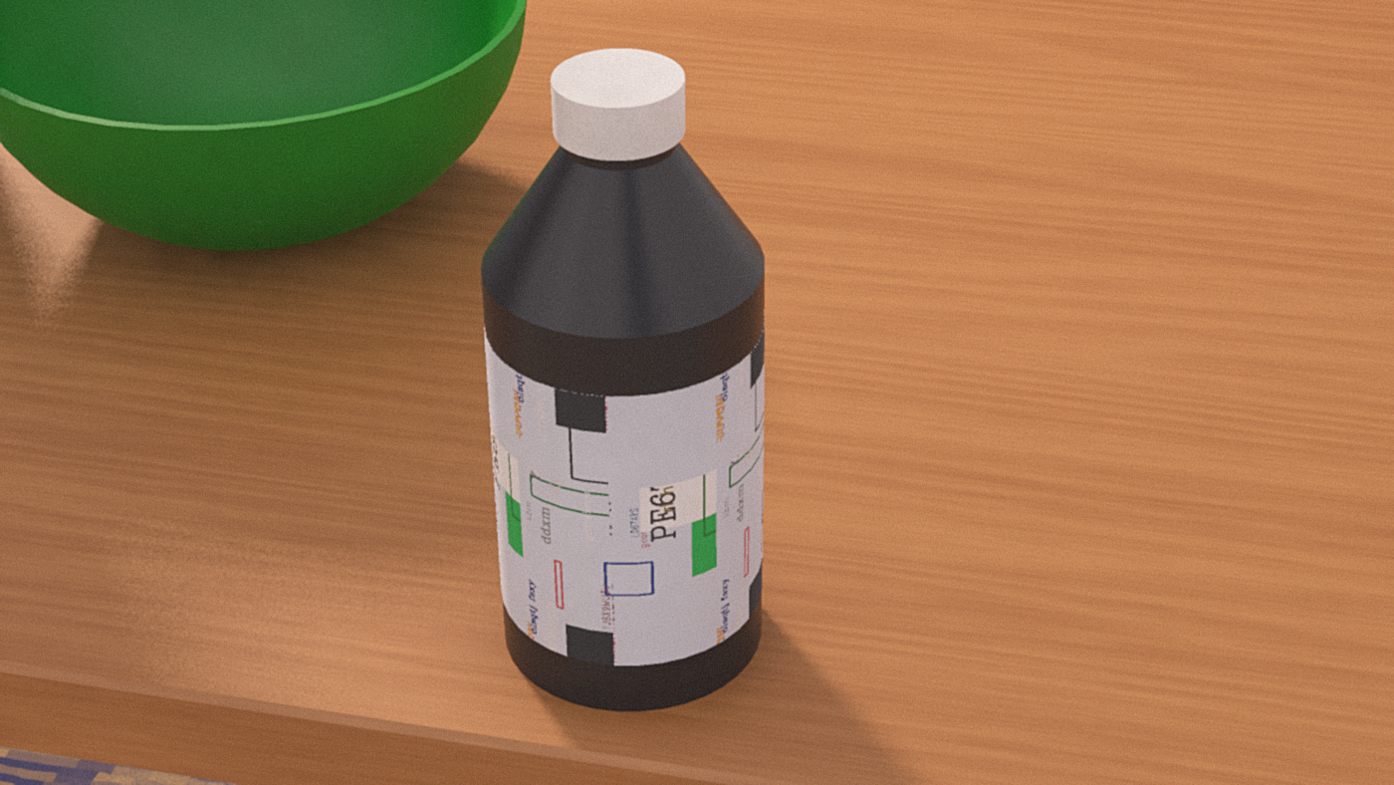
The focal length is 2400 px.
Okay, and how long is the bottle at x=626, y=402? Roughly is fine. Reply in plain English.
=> The longest visible dimension of the bottle at x=626, y=402 is 16 cm.
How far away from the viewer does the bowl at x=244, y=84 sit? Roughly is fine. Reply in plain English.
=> The camera is separated from the bowl at x=244, y=84 by 86 cm.
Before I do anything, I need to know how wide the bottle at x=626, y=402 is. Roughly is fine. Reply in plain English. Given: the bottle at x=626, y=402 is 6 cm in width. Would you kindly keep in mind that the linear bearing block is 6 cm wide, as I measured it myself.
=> The true width of the bottle at x=626, y=402 is 6 cm.
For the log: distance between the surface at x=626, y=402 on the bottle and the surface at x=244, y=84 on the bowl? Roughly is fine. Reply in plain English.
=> The segment joining the surface at x=626, y=402 on the bottle and the surface at x=244, y=84 on the bowl has a length of 34 cm.
